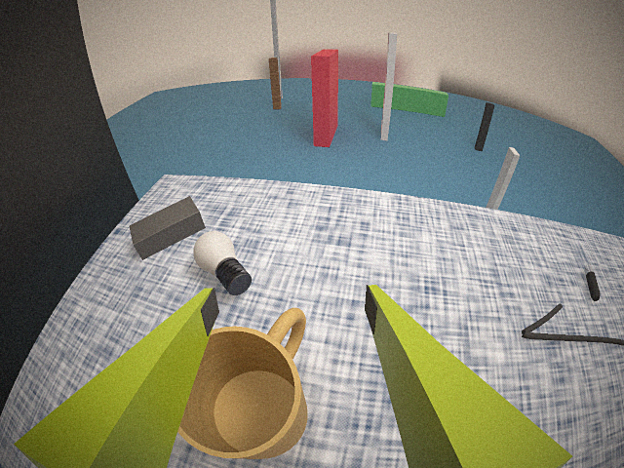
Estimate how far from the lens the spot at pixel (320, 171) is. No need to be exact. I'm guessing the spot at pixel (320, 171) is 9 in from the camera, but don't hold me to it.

Approx. 74 in.

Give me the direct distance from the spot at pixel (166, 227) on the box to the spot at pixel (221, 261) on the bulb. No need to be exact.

Approx. 4 in.

